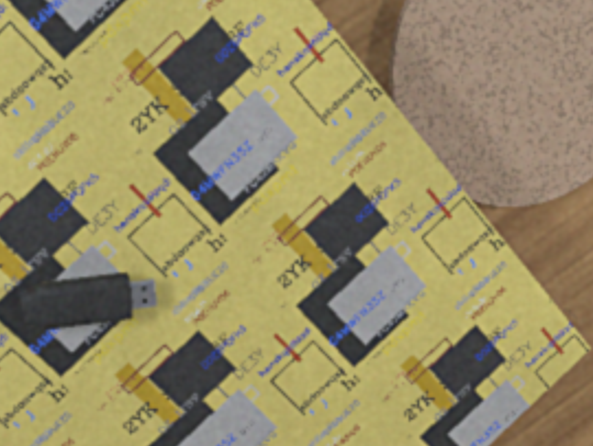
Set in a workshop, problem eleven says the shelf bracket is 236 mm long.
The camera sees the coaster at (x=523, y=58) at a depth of 312 mm.
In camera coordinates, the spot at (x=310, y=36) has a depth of 257 mm.
